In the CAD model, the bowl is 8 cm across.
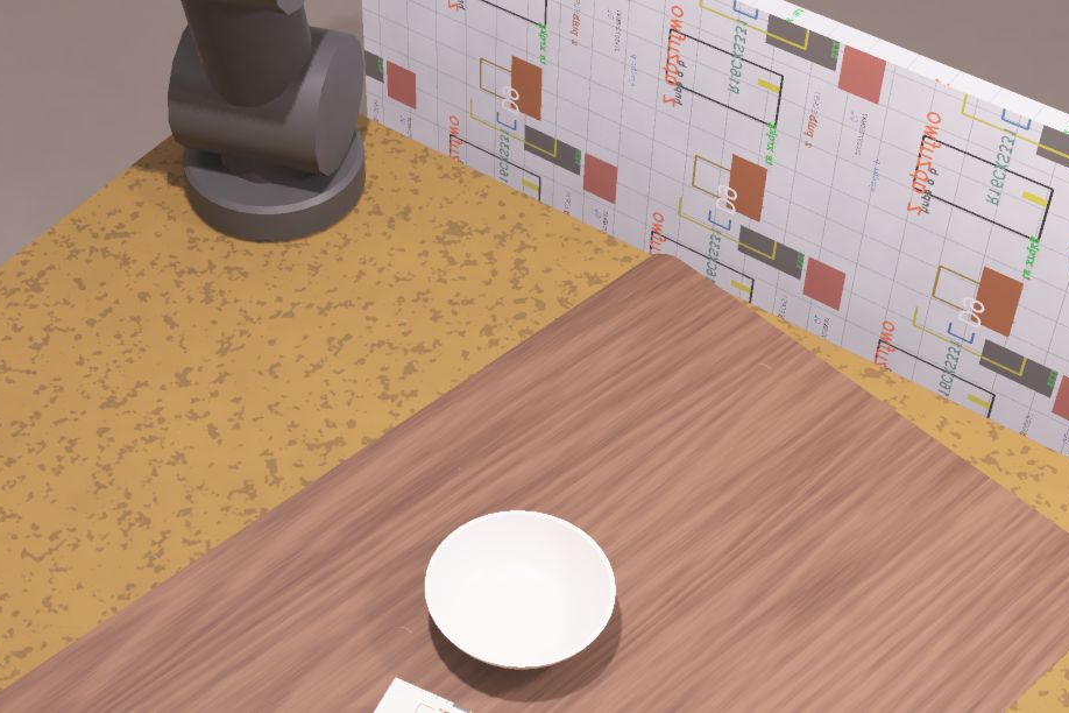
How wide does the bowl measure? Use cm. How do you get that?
Real span = 8.0 cm, as given
No estimate is needed, so the answer is 8.0 cm.
